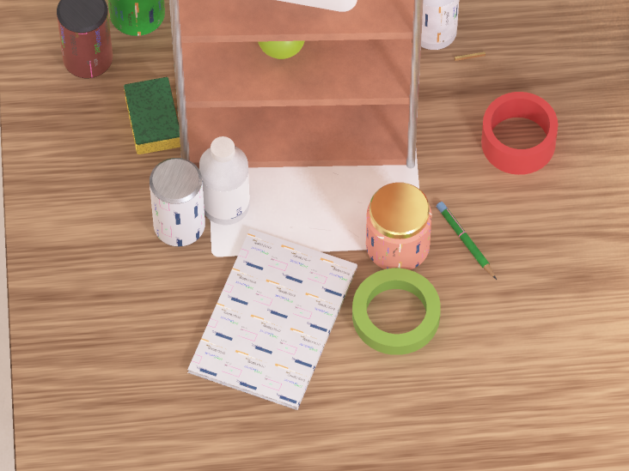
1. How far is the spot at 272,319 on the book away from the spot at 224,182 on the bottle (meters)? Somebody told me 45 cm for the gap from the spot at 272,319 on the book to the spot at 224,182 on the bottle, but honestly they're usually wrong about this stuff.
0.18
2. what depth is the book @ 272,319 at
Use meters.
4.05
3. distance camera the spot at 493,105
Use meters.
4.16
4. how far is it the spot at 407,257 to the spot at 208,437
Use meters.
0.34
